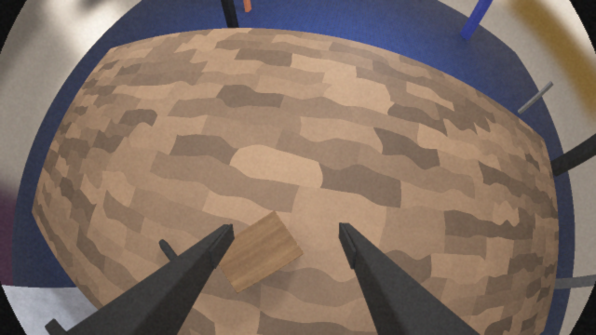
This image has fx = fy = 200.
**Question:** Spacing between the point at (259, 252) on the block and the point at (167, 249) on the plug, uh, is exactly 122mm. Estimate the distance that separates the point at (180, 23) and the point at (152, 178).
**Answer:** It comes to 2383mm.

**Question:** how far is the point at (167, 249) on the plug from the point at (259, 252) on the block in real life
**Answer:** The answer is 122mm.

